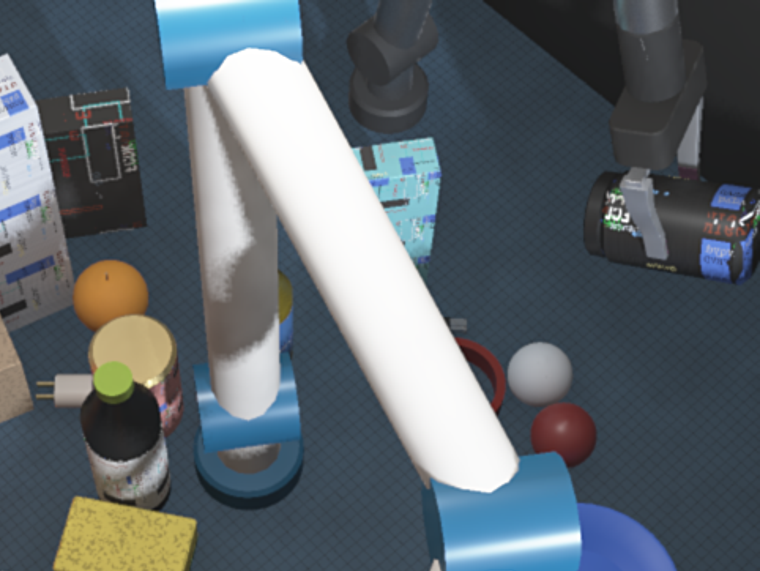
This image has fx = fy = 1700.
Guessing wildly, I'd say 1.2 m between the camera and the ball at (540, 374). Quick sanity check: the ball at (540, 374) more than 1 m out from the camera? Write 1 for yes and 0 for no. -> 1
